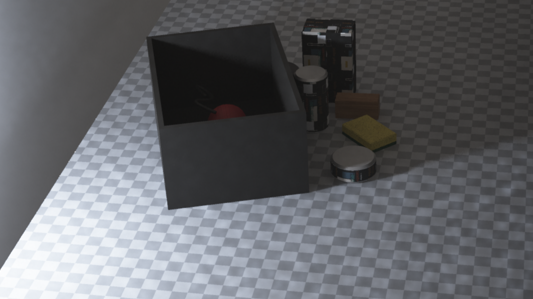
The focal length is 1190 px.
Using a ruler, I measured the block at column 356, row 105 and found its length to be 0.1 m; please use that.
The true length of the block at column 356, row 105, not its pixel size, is 0.1 m.
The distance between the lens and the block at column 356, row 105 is 2.71 m.
